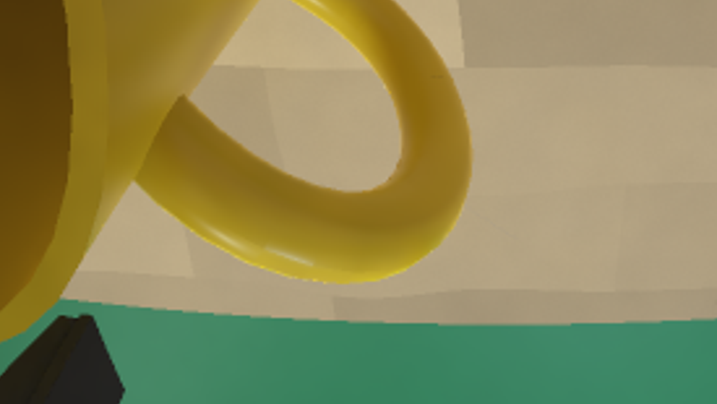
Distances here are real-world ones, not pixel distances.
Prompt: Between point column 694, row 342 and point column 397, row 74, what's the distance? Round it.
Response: 13 cm

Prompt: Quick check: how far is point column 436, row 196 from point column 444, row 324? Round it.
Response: 11 cm

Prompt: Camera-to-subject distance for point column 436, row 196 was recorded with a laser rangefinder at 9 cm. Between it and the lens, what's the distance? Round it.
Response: 9 cm

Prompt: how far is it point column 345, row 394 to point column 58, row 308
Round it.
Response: 9 cm

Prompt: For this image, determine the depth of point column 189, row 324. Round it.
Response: 22 cm

